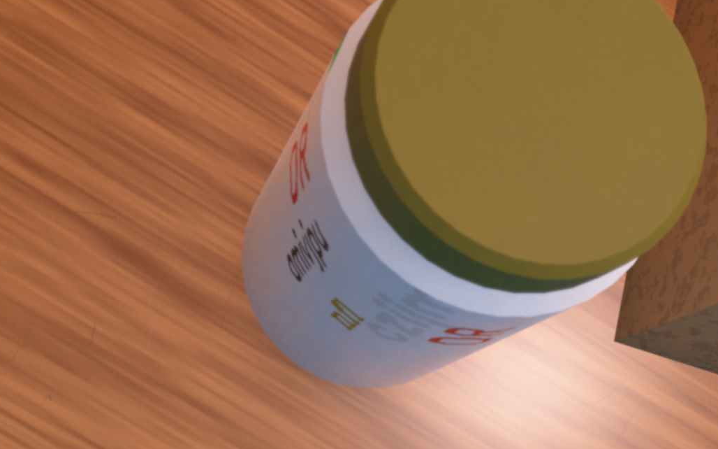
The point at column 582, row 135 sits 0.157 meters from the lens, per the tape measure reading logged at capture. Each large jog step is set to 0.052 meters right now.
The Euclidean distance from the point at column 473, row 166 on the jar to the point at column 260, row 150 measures 0.115 meters.
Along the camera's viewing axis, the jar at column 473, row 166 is 0.152 meters out.
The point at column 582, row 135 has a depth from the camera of 0.157 meters.
